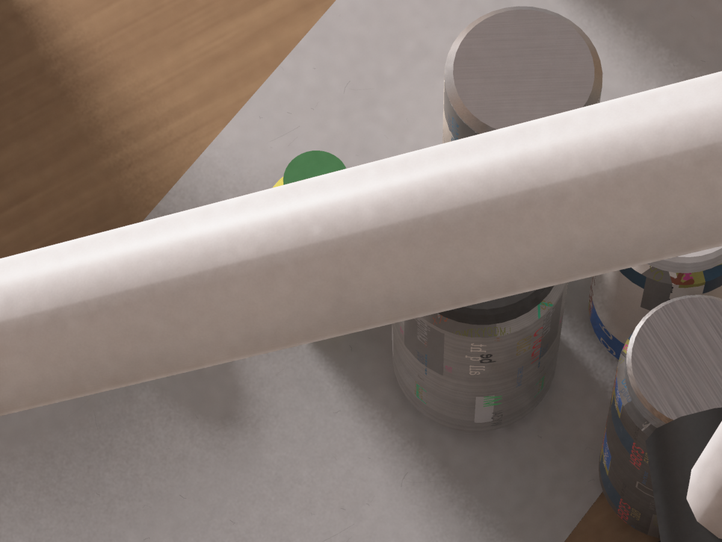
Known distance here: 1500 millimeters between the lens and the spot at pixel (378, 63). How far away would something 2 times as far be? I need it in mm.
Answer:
3000 millimeters
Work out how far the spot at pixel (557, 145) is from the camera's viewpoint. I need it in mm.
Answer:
833 millimeters
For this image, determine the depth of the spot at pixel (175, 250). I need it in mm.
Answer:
880 millimeters
